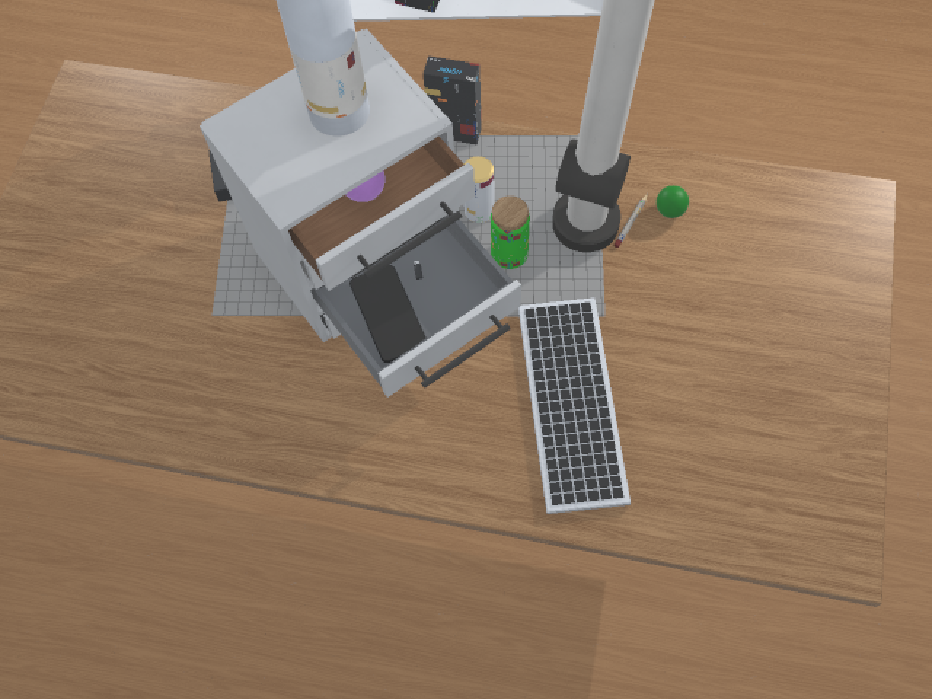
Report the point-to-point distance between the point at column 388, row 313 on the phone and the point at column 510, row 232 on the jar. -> 0.8 feet
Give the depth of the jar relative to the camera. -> 5.3 feet
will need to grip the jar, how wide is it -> 0.2 feet
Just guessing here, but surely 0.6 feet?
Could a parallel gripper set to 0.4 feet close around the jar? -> yes
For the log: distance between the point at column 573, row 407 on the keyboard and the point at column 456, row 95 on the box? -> 1.9 feet
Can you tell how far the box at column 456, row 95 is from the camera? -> 5.6 feet
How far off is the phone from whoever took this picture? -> 5.2 feet
